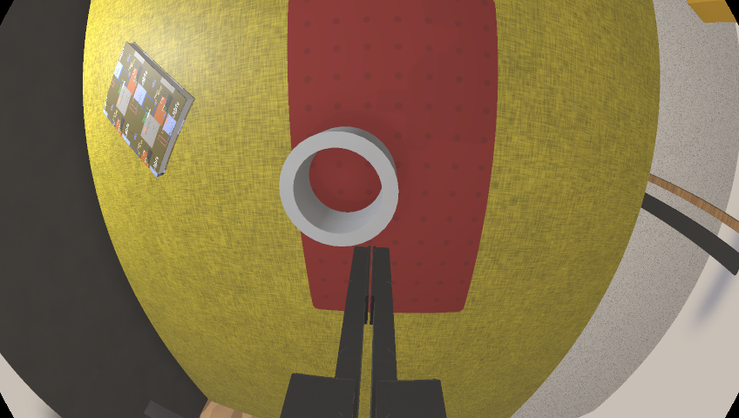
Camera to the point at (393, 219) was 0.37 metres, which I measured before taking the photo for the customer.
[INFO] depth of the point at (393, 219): 0.37 metres.
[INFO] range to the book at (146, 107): 0.3 metres.
